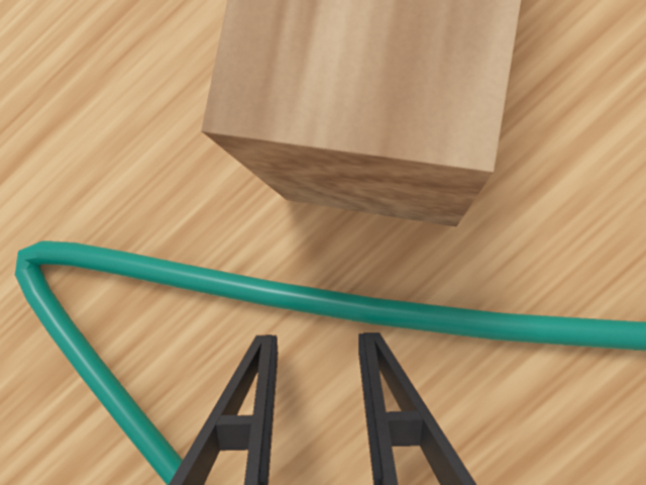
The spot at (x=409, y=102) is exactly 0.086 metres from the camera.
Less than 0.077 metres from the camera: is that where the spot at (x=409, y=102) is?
no
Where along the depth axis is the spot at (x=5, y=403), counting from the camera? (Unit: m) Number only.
0.161
